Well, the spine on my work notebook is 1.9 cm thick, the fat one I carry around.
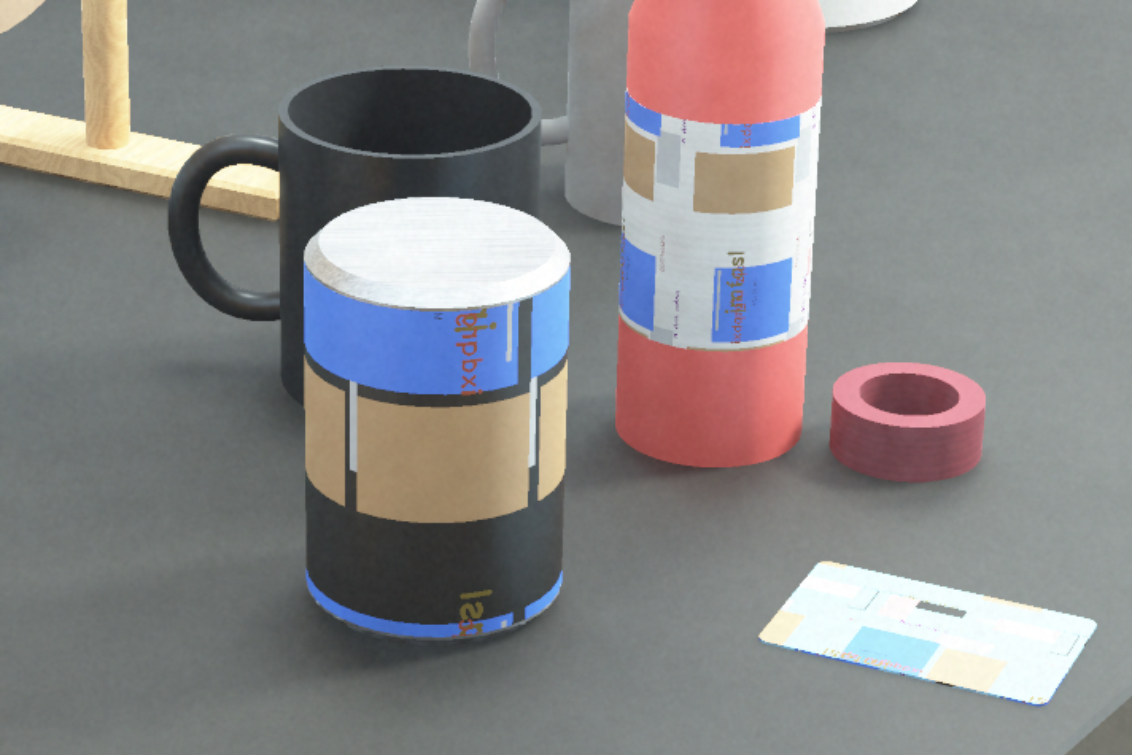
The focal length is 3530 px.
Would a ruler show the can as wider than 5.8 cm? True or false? true
